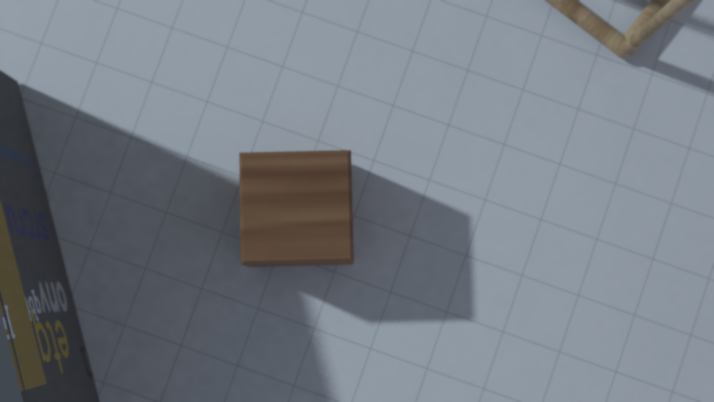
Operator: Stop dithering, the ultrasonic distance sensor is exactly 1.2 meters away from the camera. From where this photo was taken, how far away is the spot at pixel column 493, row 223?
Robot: 0.301 meters
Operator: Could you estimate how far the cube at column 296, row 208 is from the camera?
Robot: 0.272 meters
